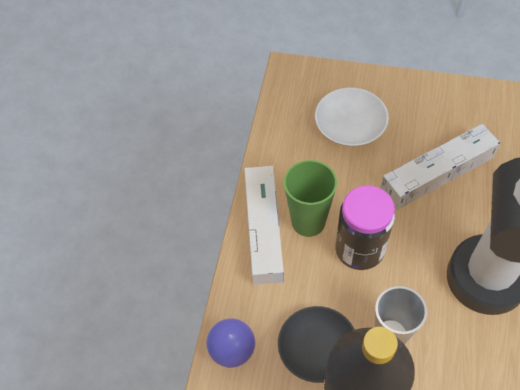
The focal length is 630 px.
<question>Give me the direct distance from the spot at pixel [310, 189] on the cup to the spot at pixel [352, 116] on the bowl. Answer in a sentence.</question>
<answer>The distance is about 197 mm.</answer>
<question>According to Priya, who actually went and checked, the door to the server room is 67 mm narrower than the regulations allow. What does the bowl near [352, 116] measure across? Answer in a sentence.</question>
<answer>My estimate is 121 mm.</answer>
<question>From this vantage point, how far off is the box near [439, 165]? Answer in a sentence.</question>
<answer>It's about 981 mm away.</answer>
